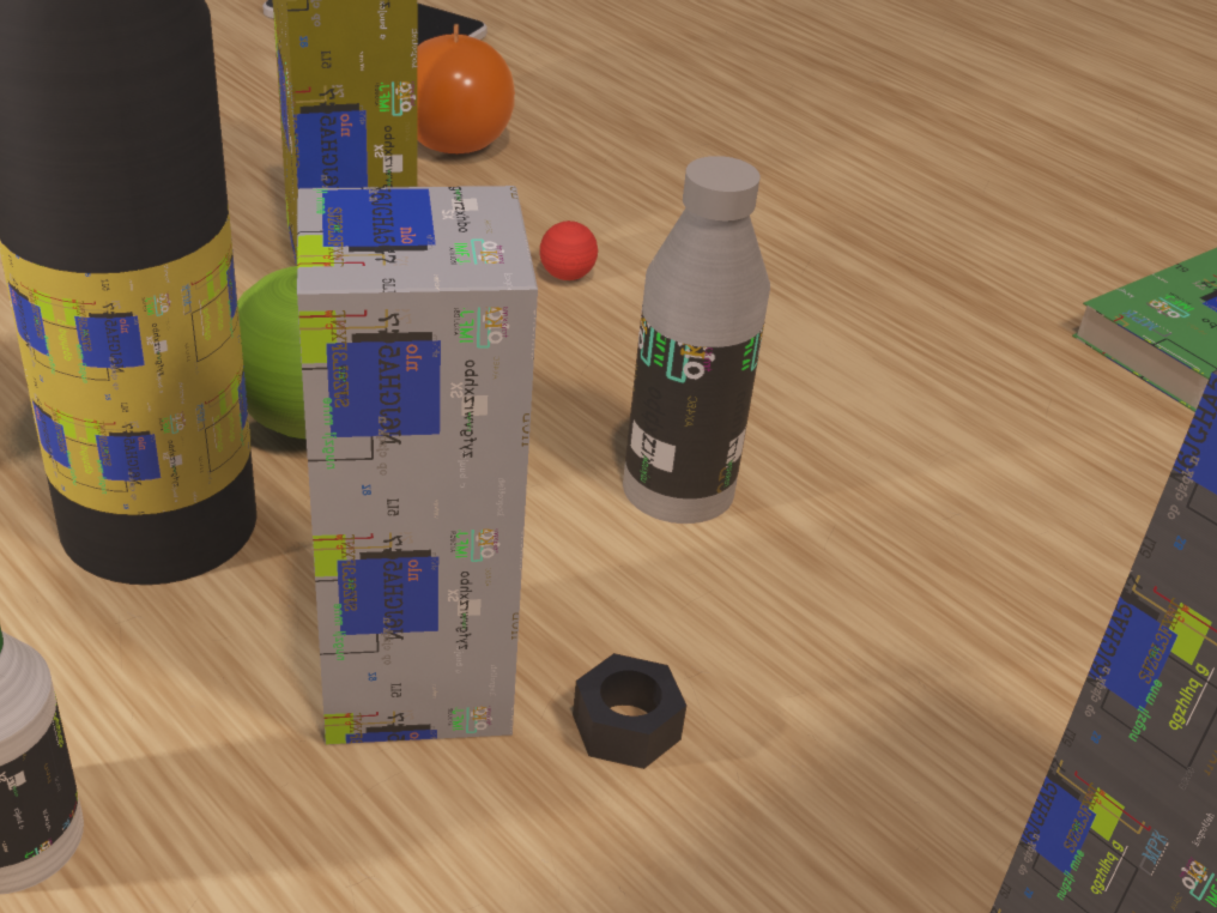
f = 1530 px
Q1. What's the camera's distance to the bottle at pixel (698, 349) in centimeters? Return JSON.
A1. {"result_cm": 64.5}

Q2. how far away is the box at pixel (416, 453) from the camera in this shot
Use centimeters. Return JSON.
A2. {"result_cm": 50.8}

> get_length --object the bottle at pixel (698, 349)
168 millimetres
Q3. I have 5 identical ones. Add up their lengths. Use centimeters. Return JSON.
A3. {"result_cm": 84}

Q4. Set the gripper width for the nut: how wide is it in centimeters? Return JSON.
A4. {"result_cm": 4.3}

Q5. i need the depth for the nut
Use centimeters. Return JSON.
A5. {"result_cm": 58.4}

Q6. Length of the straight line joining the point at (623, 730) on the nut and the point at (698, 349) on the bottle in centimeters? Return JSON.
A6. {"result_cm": 16.8}

